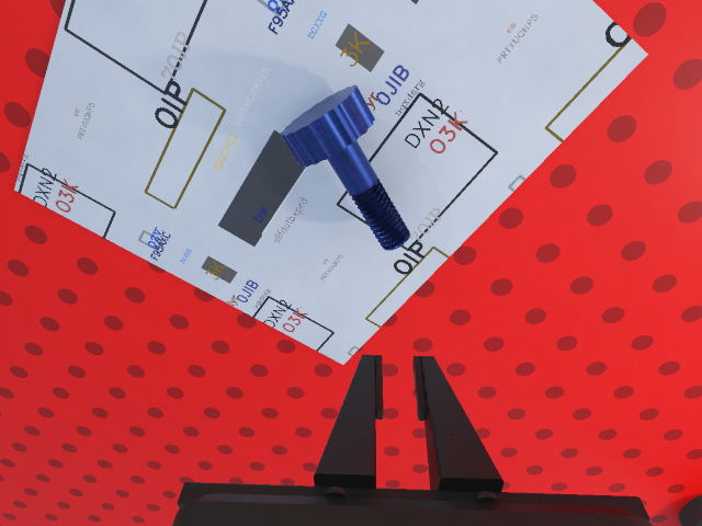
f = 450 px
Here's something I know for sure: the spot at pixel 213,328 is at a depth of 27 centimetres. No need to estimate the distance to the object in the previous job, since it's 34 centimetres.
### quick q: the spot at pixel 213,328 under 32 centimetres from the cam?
yep

